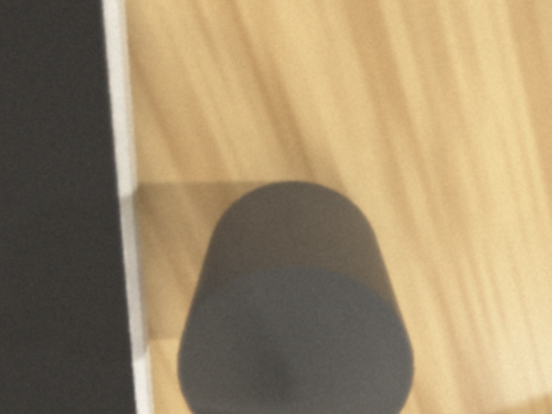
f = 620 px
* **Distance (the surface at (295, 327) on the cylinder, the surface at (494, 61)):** 62 mm
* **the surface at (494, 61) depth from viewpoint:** 113 mm
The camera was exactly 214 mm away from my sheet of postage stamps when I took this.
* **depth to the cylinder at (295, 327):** 90 mm
